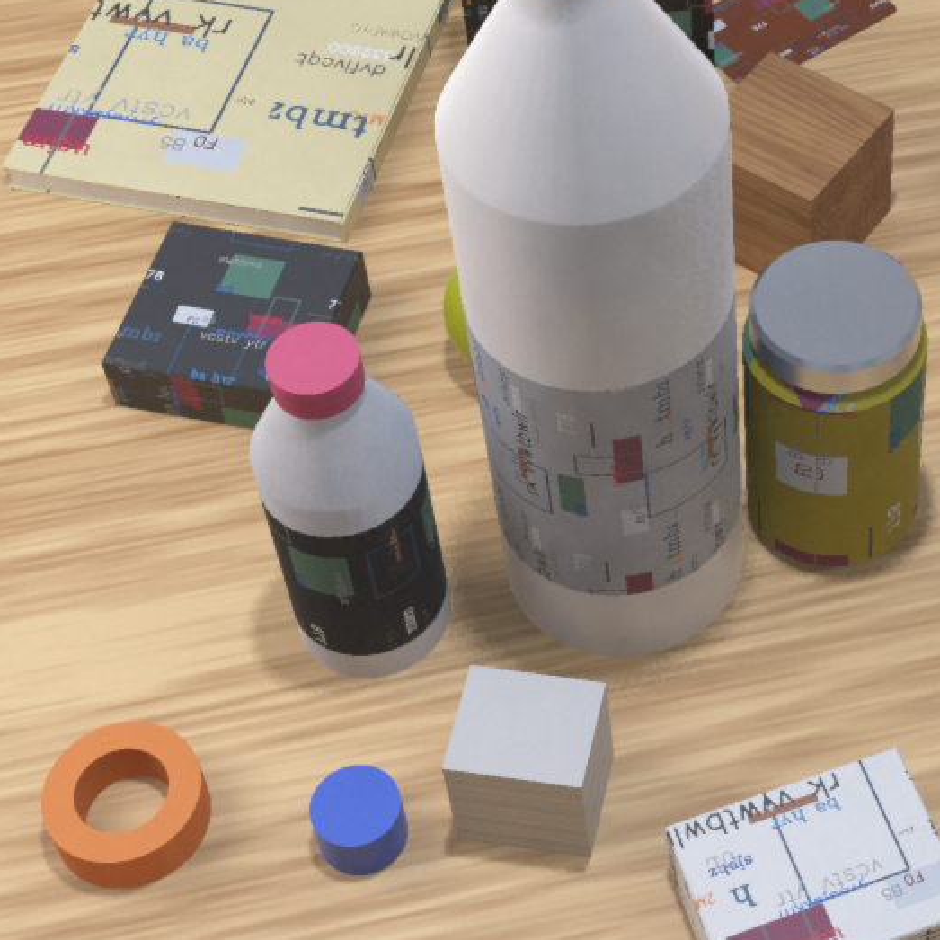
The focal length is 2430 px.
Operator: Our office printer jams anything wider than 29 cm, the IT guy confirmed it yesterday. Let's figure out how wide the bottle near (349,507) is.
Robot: 5.3 cm
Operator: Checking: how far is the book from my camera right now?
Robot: 106.2 cm
